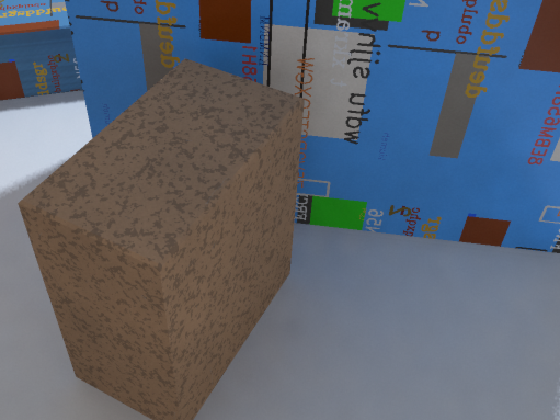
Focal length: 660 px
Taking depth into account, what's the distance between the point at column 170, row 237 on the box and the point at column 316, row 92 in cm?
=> 9cm
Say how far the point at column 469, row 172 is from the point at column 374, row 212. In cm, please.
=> 3.9cm
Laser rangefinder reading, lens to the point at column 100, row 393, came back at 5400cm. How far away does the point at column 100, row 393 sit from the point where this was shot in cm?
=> I think there's been a mix-up: it looks like 21cm, not 5400cm.
